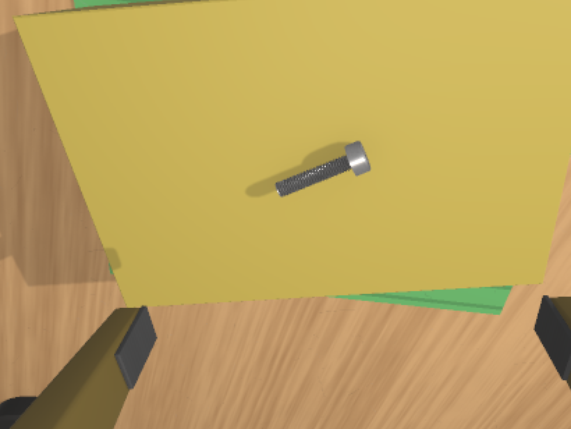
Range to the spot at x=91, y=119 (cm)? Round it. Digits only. 20
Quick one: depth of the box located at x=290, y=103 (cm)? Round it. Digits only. 19
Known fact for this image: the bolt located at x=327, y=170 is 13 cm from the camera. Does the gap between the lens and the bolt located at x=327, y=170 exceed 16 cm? no
